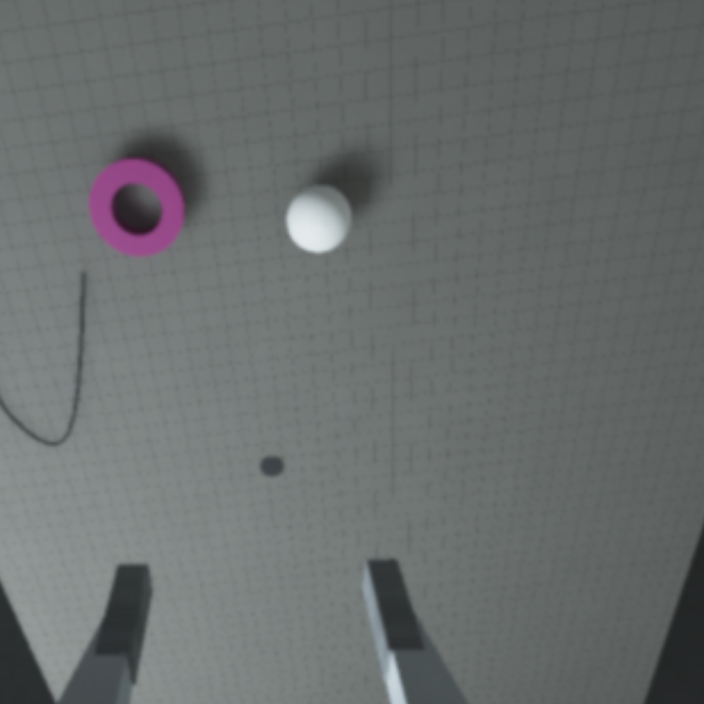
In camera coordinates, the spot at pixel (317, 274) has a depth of 413 millimeters.
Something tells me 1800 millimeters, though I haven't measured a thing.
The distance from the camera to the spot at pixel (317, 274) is 413 millimeters.
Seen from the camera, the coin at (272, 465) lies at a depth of 470 millimeters.
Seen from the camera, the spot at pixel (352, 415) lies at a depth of 465 millimeters.
